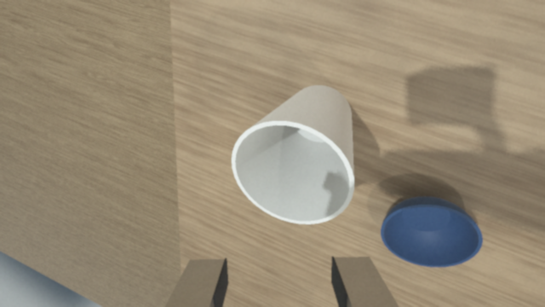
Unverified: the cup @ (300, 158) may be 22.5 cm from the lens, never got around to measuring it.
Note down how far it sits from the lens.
26.8 cm
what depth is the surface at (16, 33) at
150.4 cm
